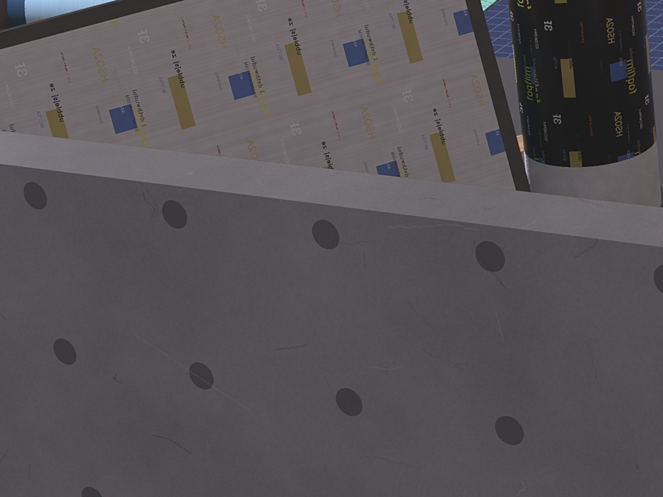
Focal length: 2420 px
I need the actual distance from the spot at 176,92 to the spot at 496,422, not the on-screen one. about 0.678 metres
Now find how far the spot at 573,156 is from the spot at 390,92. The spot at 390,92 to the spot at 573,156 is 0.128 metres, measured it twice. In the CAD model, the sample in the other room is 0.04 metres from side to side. 0.128 metres
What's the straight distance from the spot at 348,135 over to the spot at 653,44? about 2.952 metres
